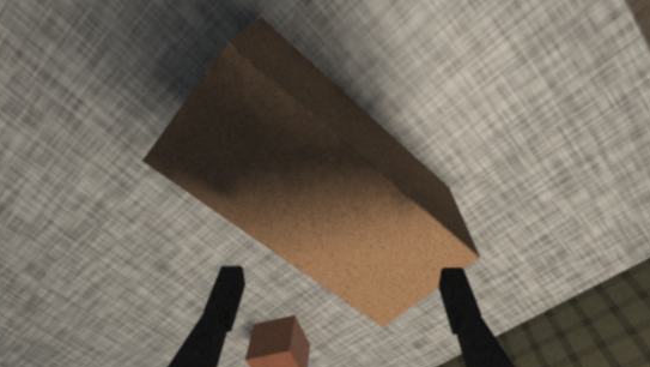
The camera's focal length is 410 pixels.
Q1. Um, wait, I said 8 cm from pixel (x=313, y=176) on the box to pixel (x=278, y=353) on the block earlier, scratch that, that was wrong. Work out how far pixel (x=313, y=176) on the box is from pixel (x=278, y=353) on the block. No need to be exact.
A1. Approx. 18 cm.

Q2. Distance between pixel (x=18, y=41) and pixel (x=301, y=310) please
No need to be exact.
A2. Approx. 27 cm.

